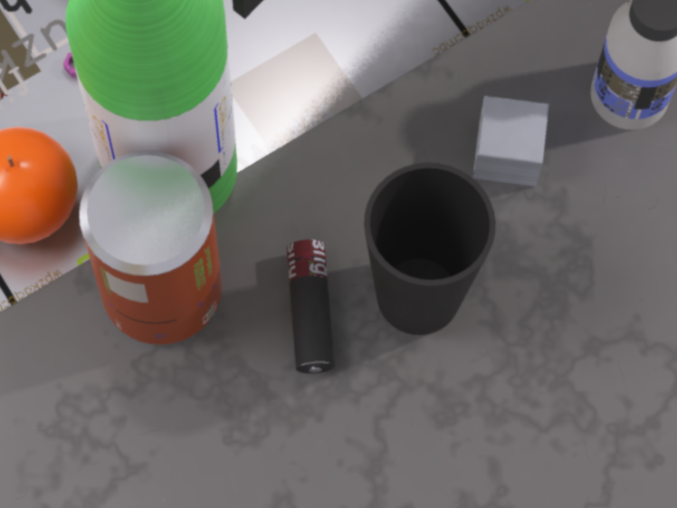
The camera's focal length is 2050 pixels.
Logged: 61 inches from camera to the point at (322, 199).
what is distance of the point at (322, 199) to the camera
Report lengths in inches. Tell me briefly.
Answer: Depth: 61 inches.
